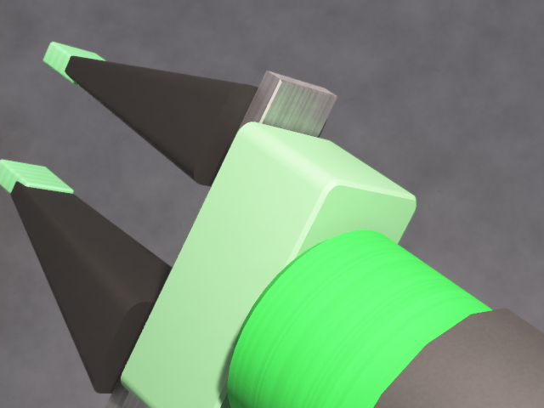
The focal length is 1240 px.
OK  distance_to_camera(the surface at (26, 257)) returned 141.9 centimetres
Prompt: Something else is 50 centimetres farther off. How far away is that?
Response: Going by the figure you gave, it's 191.9 centimetres.

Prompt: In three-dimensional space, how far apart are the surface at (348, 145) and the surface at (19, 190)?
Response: 111.9 centimetres

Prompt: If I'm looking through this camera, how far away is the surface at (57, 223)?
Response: The camera is 33.4 centimetres from the surface at (57, 223).

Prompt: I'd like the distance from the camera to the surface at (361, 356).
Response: 25.3 centimetres.

